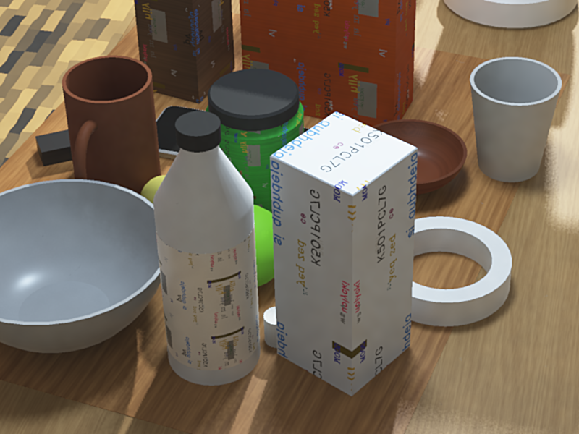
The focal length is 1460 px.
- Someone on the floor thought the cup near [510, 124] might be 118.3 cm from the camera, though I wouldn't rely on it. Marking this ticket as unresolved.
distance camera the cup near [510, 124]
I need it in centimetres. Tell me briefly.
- 121 cm.
